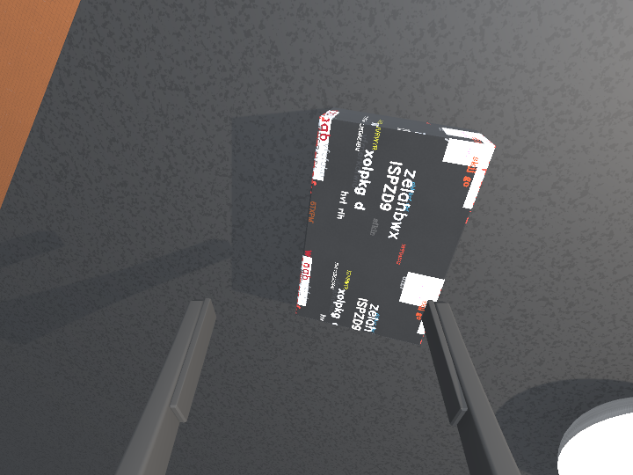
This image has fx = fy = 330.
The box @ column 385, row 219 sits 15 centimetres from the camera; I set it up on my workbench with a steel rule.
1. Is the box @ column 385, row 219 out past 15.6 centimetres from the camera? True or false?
false
